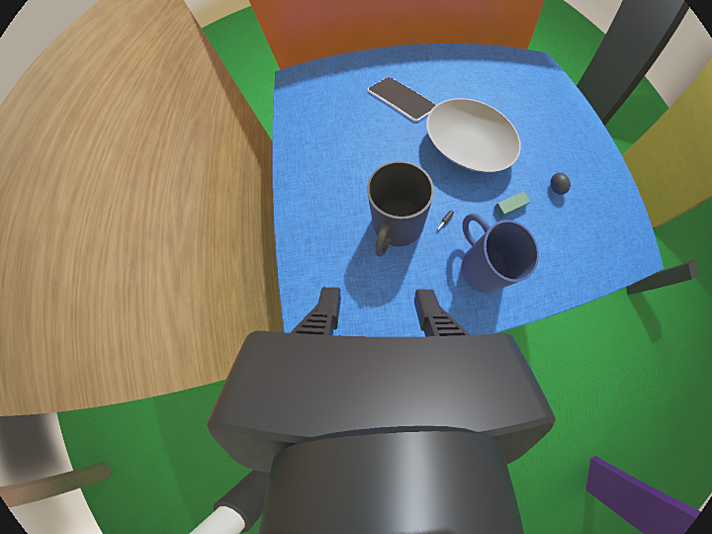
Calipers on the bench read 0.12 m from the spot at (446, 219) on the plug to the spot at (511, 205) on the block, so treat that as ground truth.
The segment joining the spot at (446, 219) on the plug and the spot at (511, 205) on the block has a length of 0.12 m.
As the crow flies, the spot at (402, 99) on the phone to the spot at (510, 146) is 0.24 m.
